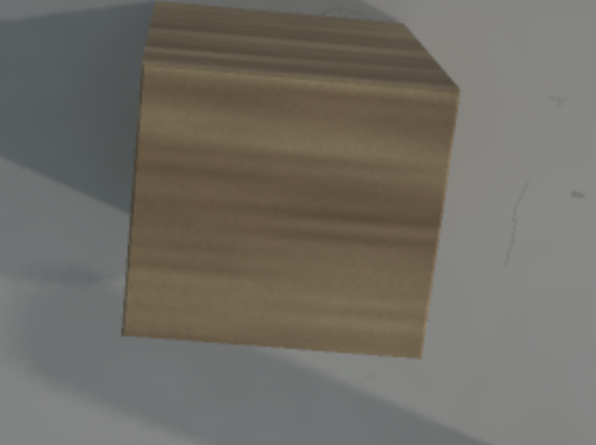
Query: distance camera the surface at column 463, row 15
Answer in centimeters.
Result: Roughly 27 cm
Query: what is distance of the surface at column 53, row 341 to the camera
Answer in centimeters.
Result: Roughly 29 cm
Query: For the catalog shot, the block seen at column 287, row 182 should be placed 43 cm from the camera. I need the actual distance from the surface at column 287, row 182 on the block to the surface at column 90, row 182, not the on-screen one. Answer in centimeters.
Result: Roughly 8 cm
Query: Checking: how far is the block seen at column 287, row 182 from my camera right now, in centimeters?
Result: Roughly 21 cm
